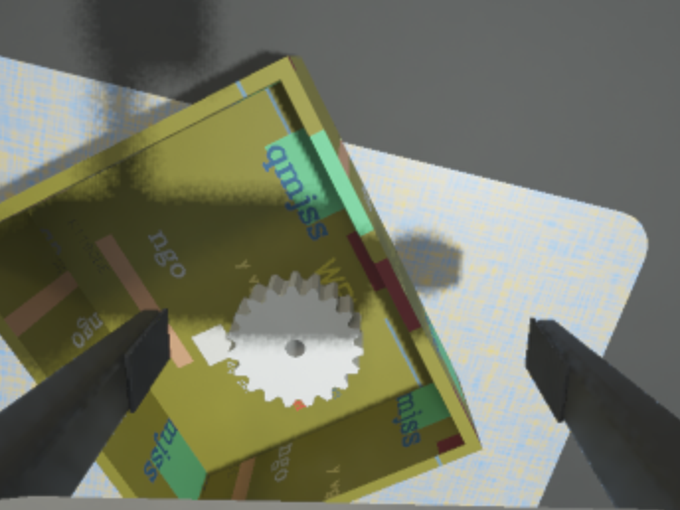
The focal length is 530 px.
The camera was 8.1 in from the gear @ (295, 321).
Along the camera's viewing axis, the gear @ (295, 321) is 8.1 in out.
